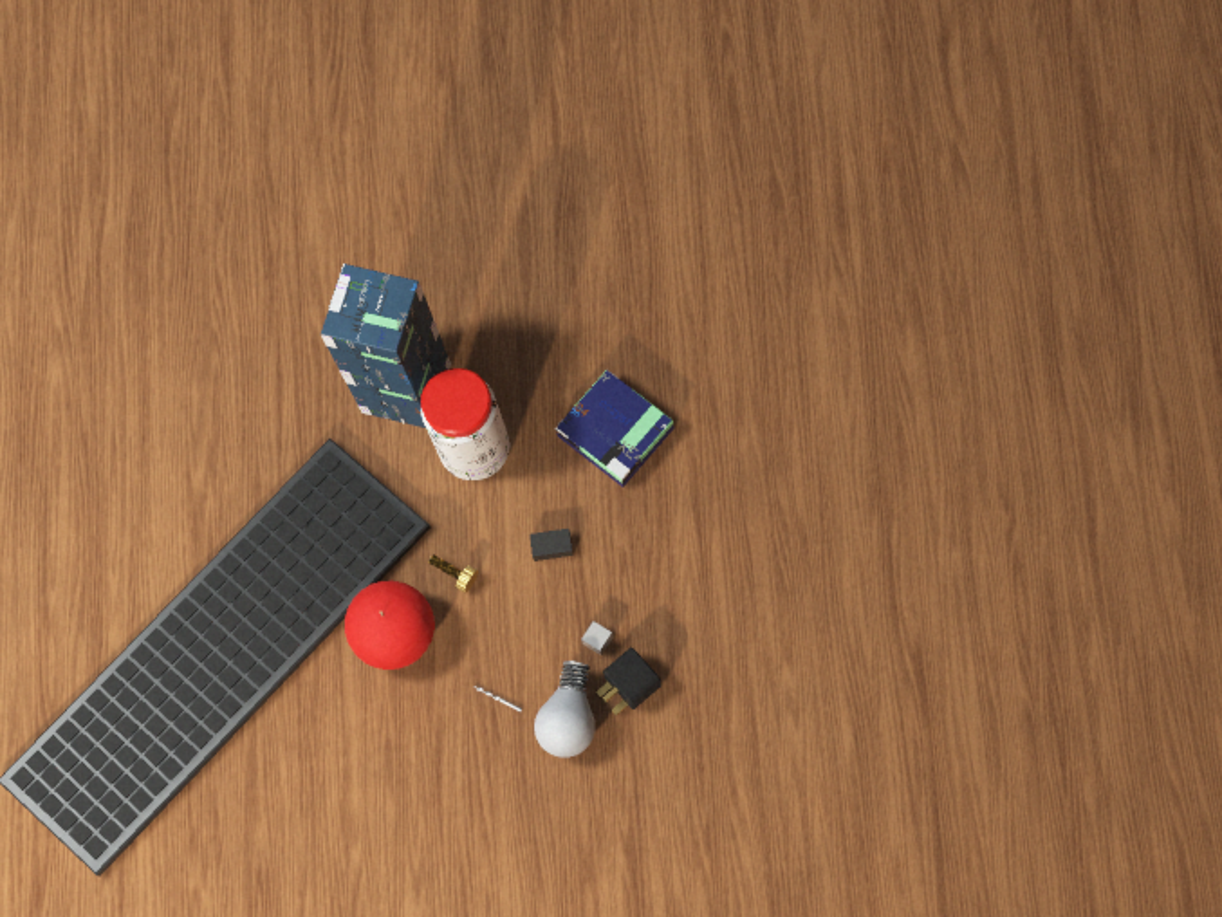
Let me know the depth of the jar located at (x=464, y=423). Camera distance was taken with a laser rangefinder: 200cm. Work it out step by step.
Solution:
Depth = 200.0 cm (from the question)
Answer: 200.0 cm
